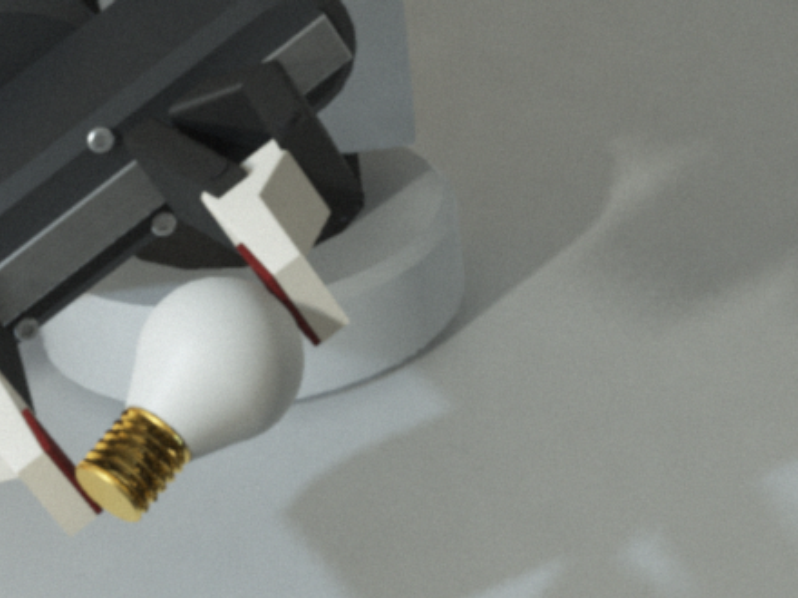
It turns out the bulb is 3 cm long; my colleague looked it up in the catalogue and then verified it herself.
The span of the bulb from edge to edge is 1.7 cm.
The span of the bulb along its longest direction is 3 cm.
